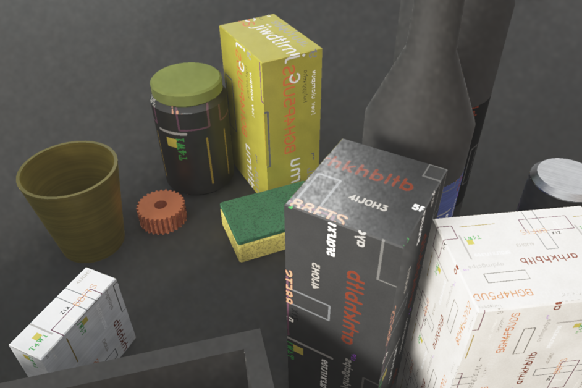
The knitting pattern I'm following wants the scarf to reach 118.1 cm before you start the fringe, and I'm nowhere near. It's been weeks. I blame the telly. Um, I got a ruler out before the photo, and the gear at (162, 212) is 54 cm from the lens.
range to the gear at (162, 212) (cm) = 54
